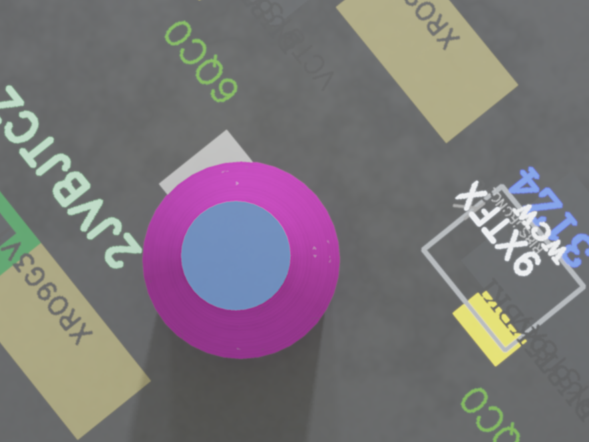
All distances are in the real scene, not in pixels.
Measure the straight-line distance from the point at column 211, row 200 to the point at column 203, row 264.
around 3.4 centimeters
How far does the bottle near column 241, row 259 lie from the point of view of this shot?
around 42.9 centimeters
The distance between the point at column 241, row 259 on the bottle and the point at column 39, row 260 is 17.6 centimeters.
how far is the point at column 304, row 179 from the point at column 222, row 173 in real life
around 11.9 centimeters
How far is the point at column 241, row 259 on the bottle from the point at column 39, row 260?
17.6 centimeters
